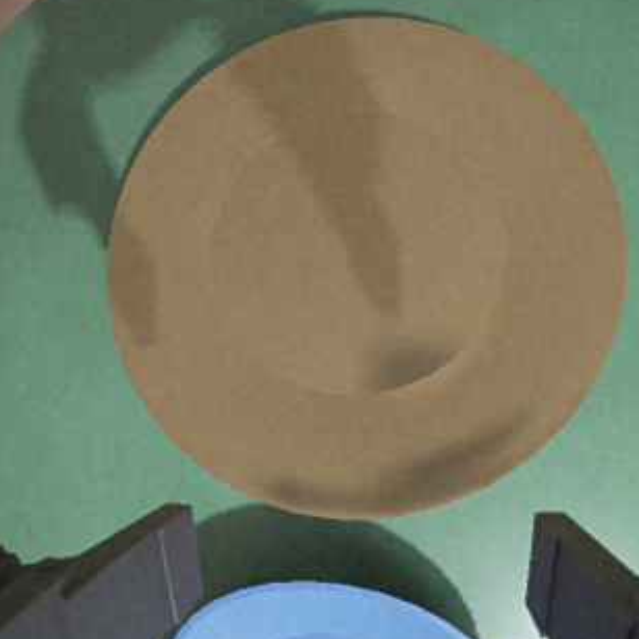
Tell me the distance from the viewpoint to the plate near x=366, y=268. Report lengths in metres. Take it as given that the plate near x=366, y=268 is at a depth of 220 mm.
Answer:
0.22 m
